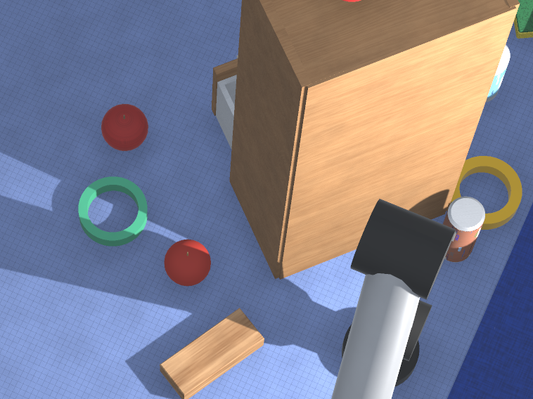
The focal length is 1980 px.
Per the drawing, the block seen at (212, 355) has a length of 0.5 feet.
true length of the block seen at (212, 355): 0.5 feet
